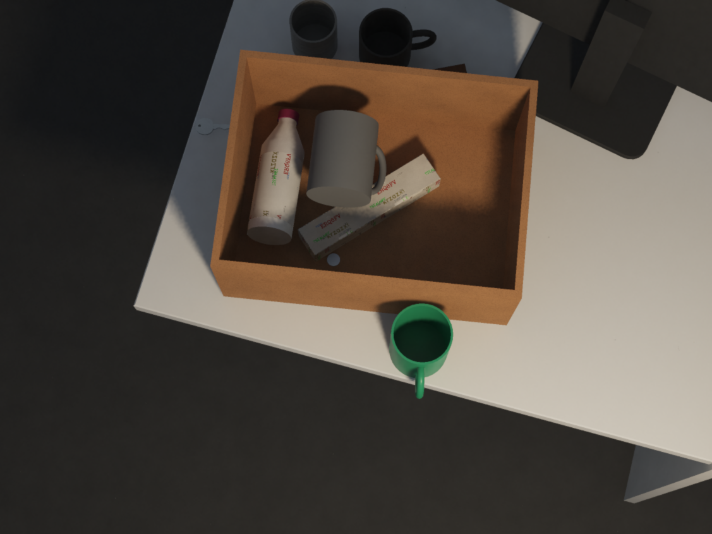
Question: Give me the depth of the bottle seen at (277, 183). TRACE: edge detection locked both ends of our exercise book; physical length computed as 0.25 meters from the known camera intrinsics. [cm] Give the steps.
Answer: Physical span ≈ 20.0 cm
Edge pixels: (267, 244), (290, 109)
Apparent span = √((290 - 267)² + (244 - 109)²) = 137 px
Focal length ≈ 1280 px
Depth = focal length · physical span / apparent span = 1280 · 20.0 / 137 = 186.9 cm
